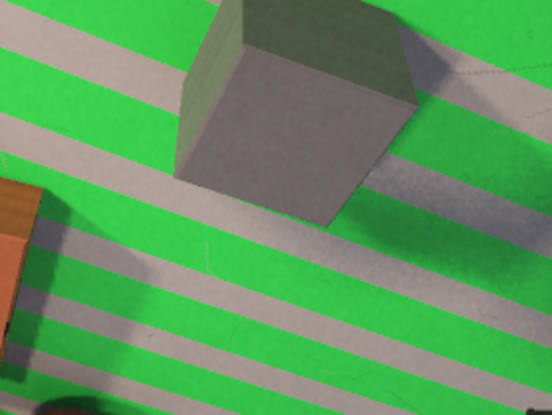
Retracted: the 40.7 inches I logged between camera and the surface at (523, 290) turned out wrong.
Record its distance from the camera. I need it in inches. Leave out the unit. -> 9.3
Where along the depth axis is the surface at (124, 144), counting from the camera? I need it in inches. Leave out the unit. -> 7.6
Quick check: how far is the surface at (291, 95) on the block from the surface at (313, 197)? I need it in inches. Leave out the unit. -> 1
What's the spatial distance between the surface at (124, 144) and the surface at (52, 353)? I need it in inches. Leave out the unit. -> 3.9
